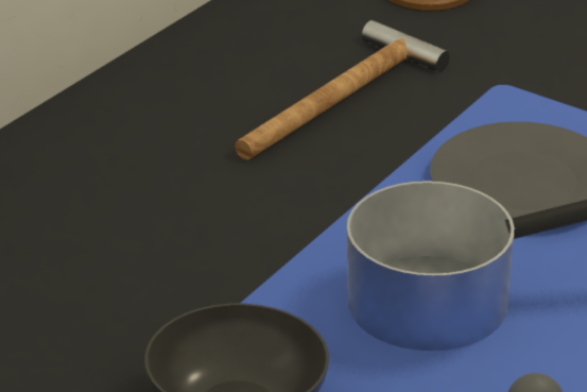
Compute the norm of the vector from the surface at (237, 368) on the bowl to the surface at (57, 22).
About 0.59 m.

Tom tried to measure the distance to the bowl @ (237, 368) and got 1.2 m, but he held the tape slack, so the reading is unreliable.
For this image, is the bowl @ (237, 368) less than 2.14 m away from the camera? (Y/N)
N.

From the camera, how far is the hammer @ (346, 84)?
About 3.31 m.

